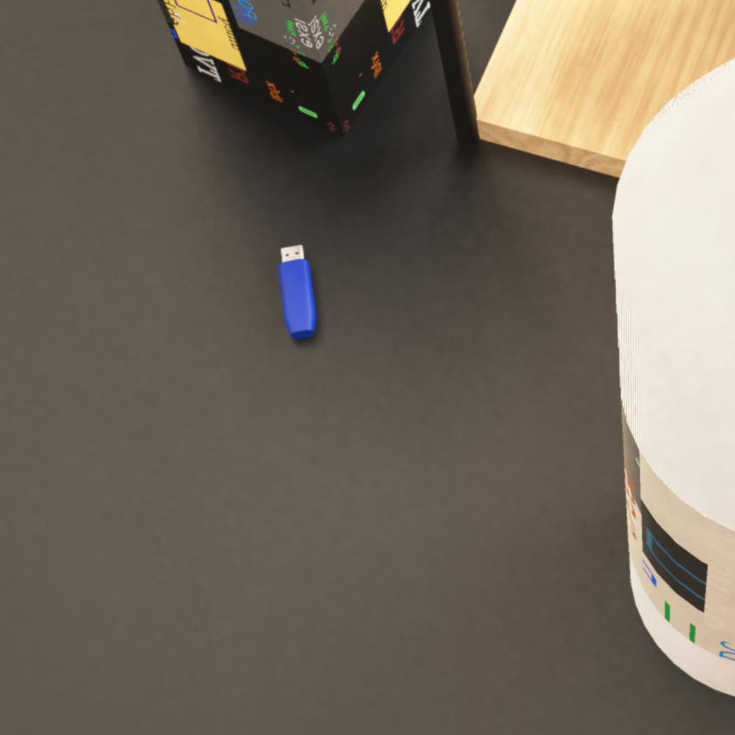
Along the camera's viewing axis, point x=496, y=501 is 59.6cm out.
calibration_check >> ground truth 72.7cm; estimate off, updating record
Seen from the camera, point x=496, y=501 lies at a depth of 72.7cm.
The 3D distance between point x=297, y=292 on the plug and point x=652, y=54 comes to 19.1cm.
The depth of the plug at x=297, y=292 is 77cm.
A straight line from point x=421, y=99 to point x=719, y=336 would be 41.3cm long.
